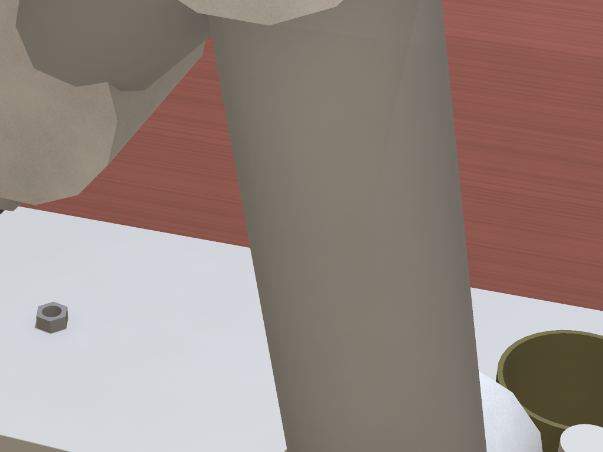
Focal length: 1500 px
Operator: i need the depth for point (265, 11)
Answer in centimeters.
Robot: 45.2 cm
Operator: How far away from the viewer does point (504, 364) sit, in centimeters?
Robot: 82.2 cm
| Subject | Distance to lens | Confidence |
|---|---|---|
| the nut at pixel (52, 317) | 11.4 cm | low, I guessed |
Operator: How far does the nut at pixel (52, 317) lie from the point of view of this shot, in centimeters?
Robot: 98.4 cm
